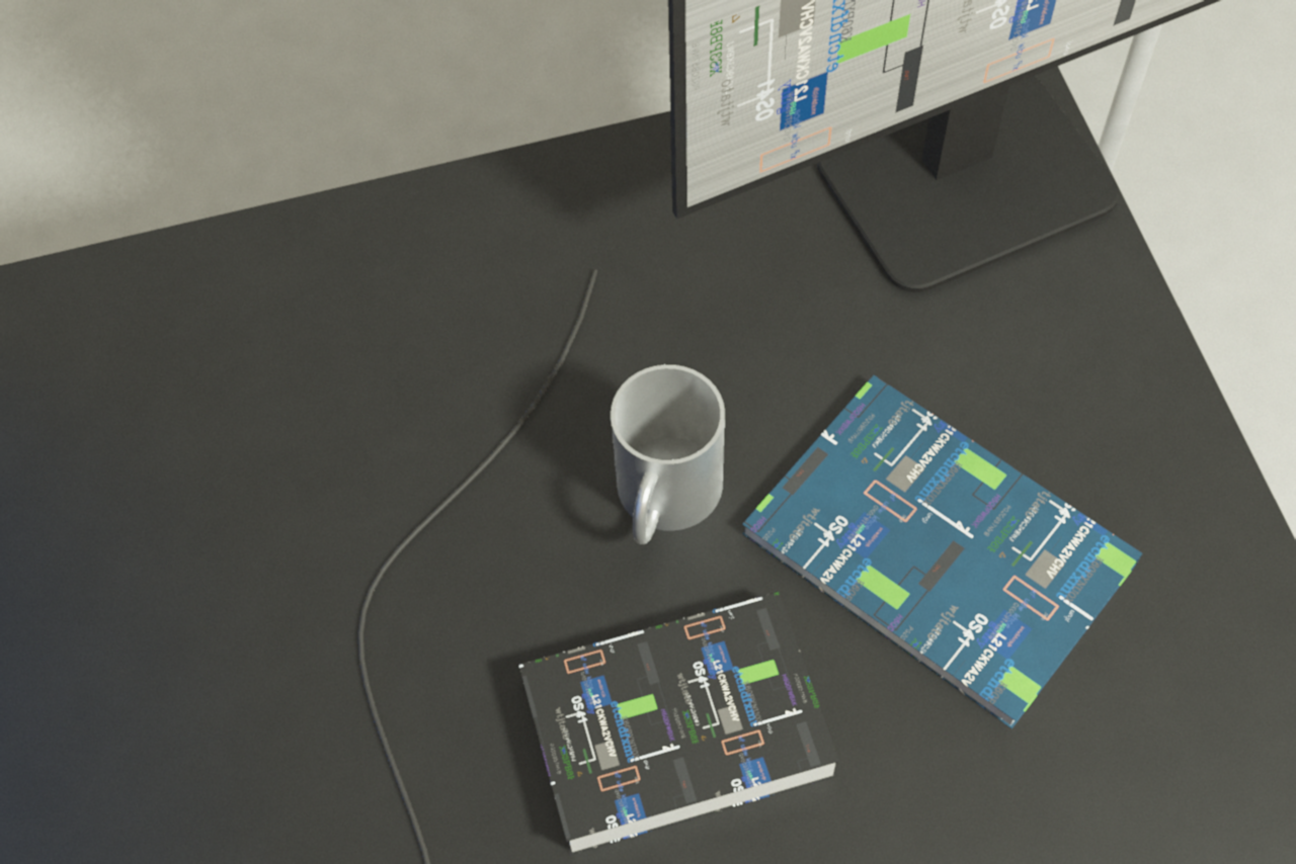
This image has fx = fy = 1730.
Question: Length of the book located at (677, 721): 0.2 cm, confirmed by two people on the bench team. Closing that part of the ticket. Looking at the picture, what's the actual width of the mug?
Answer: 0.08 meters

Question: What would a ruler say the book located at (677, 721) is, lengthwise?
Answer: It looks closer to 0.2 meters, so I'd double-check that 0.2 cm.

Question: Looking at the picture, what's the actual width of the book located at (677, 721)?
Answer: 0.14 meters

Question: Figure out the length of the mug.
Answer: 0.13 meters

